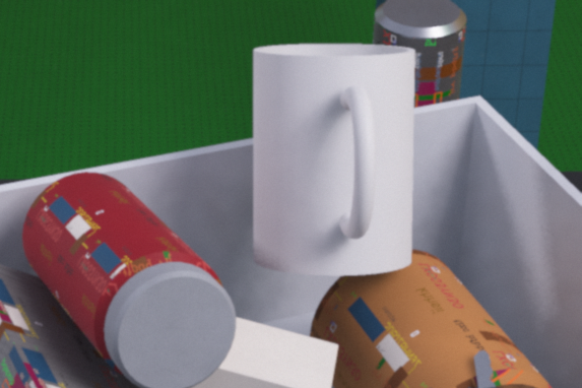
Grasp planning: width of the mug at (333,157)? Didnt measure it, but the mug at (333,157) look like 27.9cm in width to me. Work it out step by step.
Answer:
Depth ≈ 86.8 cm
Edge pixels: (254, 159), (412, 159)
Apparent span = 412 − 254 = 158 px
Focal length ≈ 1800 px
Physical span = depth × apparent span / focal length = 86.8 × 158 / 1800 = 7.6 cm
